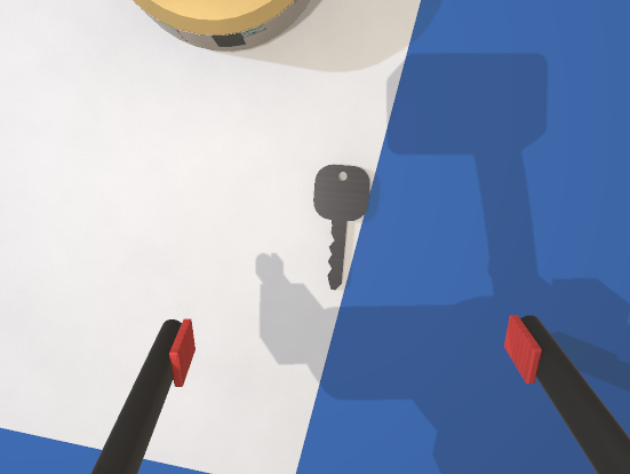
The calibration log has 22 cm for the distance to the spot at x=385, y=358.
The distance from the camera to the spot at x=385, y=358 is 22 cm.
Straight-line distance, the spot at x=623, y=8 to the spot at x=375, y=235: 13.2 cm.
